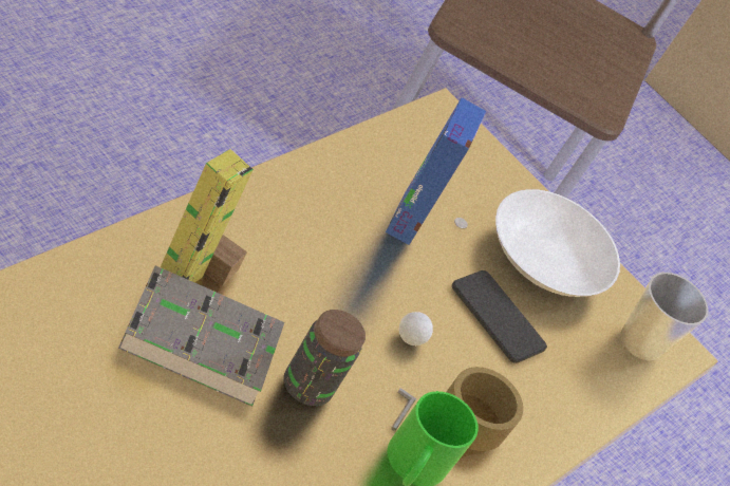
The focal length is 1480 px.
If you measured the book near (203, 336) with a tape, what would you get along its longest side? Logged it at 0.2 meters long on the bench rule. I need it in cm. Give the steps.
Actual size = 20.0 cm (your figure)
So the length is 20.0 cm.
